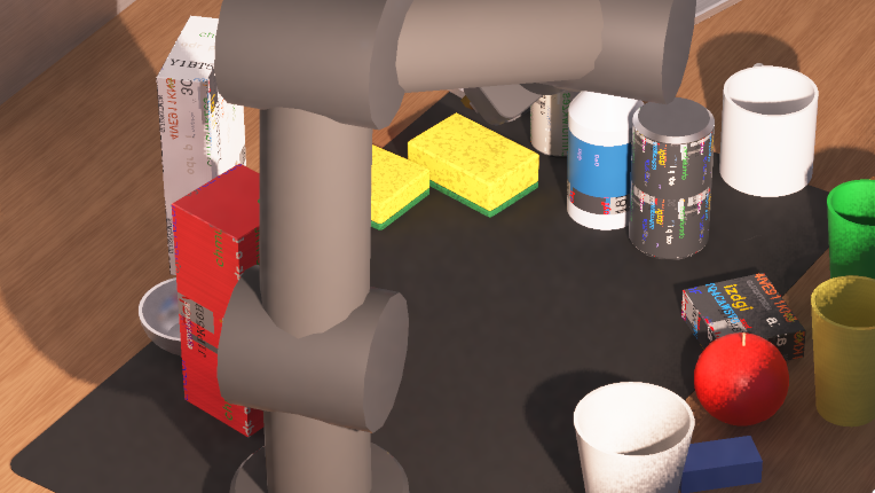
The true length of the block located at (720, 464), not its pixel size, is 0.06 m.
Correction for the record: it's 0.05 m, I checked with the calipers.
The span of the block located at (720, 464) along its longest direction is 0.05 m.
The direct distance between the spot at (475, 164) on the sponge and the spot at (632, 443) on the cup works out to 0.33 m.
